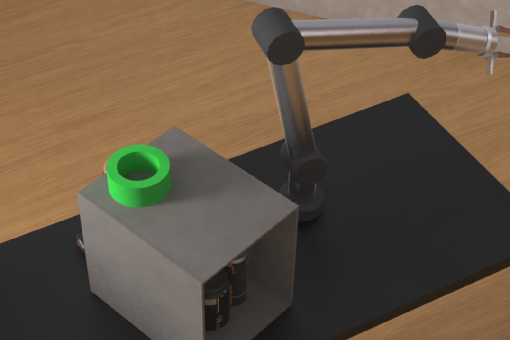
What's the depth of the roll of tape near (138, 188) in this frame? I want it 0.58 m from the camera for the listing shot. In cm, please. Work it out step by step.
Actual span ≈ 11.0 cm
Endpoints: (107, 177), (170, 174)
Apparent span = √((170 - 107)² + (177 - 174)²) = 63 px
Focal length ≈ 1070 px
Depth = focal length × actual span / apparent span = 1070 × 11.0 / 63 = 186.8 cm
